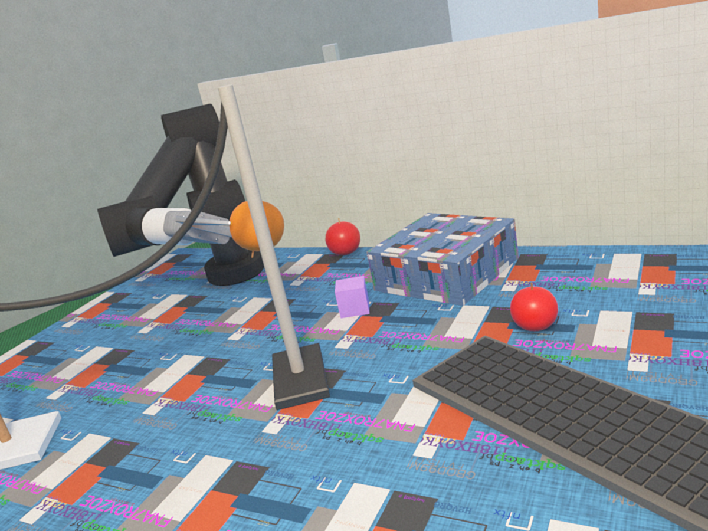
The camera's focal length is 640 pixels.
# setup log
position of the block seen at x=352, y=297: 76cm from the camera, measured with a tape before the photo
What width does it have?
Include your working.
Depth = 76.0 cm (your figure)
Edges: (337, 299), (367, 294)
Span in pixels = sqrt((367 - 337)^2 + (299 - 294)^2) = 30 px
Real span = depth * span in pixels / focal length = 76.0 * 30 / 640 = 3.6 cm
